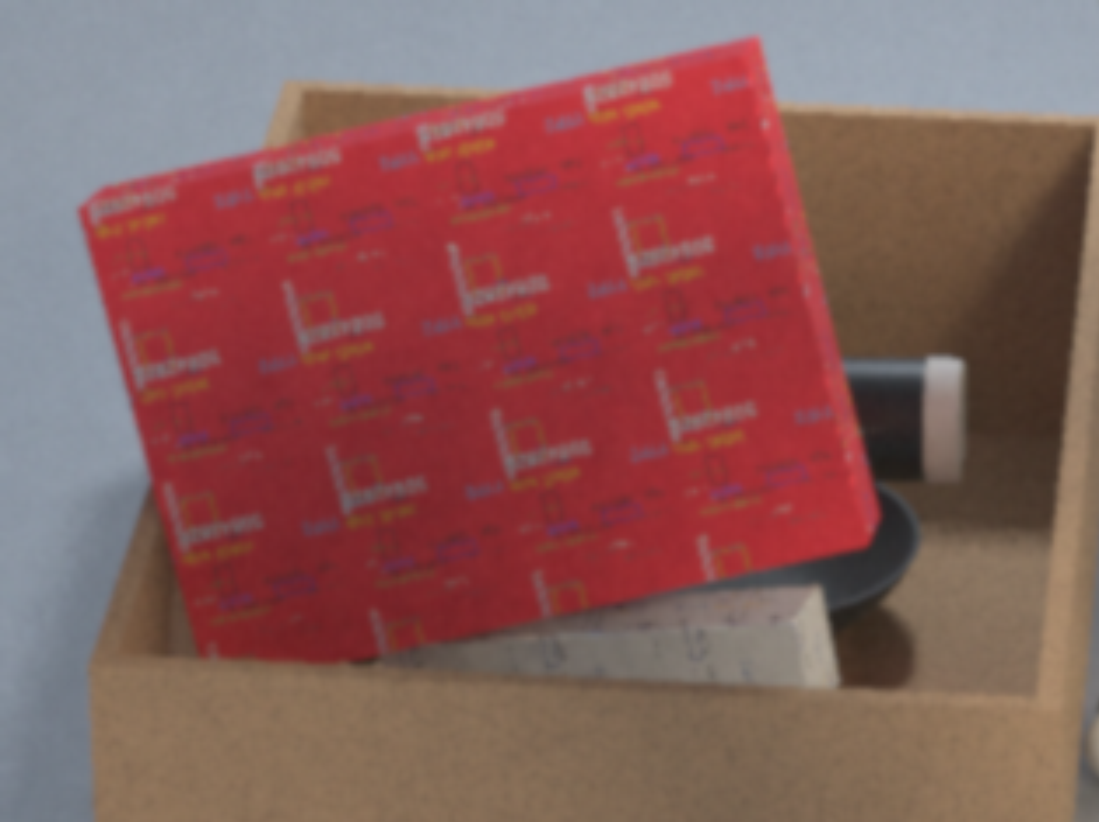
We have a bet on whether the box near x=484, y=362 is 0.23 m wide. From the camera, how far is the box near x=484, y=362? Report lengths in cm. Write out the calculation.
Actual size: about 29.7 cm
Edge pixels: (142, 445), (821, 288)
Size in pixels = sqrt((821 - 142)^2 + (445 - 288)^2) = 697 px
Focal length: about 7740 px
Depth = focal length * actual size / size in pixels = 7740 * 29.7 / 697 = 329.8 cm
